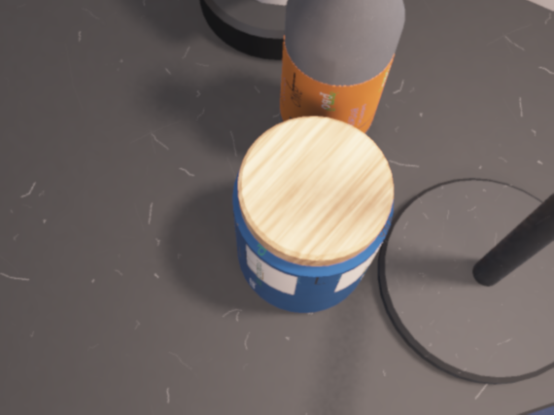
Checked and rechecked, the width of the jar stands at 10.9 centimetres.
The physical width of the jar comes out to 10.9 centimetres.
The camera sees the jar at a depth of 45.1 centimetres.
